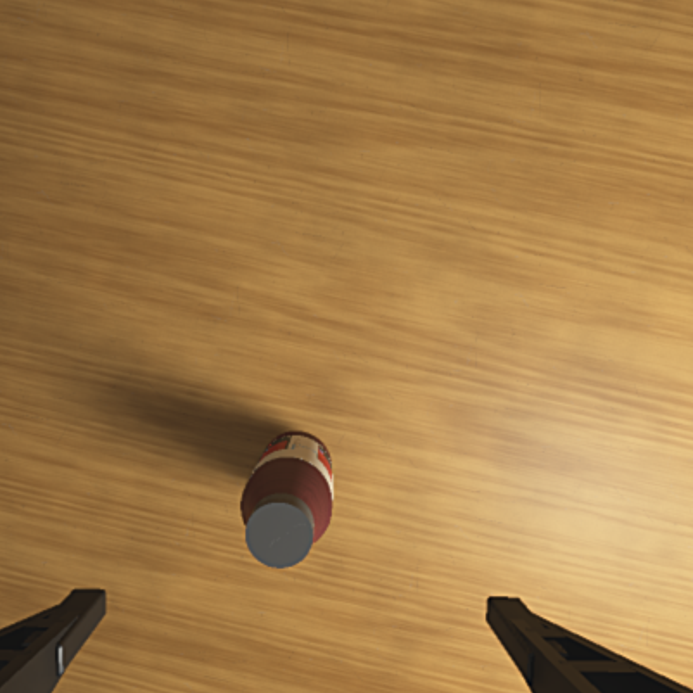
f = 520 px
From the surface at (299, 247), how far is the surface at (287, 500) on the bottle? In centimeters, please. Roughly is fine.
~17cm.
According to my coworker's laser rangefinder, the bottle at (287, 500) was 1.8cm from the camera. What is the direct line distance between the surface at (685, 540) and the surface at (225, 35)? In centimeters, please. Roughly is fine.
~43cm.
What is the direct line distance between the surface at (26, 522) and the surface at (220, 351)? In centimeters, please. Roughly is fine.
~18cm.
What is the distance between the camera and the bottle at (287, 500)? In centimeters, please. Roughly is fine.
Roughly 23cm. The 1.8cm figure must have the wrong number or unit.
